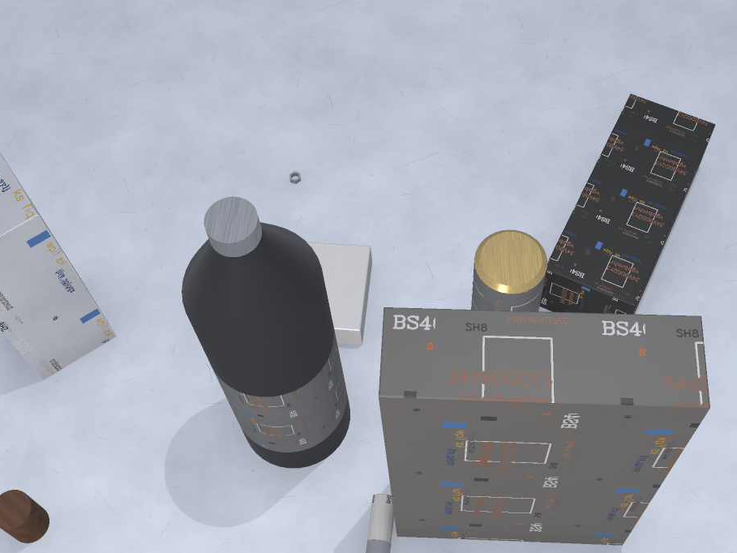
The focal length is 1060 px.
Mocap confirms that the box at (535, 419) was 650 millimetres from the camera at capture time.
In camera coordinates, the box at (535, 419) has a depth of 650 millimetres.
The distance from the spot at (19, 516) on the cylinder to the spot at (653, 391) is 558 millimetres.
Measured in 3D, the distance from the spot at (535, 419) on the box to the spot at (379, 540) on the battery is 304 millimetres.
